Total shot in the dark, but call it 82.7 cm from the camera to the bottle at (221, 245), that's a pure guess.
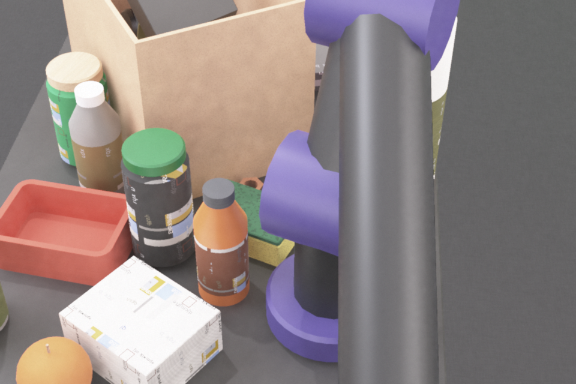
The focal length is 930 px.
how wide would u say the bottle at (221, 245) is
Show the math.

Depth ~ 89.7 cm
Edges: (195, 243), (248, 241)
Size in the image = sqrt((248 - 195)**2 + (243 - 241)**2) = 53 px
Physical size = depth * size in the image / focal length = 89.7 * 53 / 930 = 5.1 cm
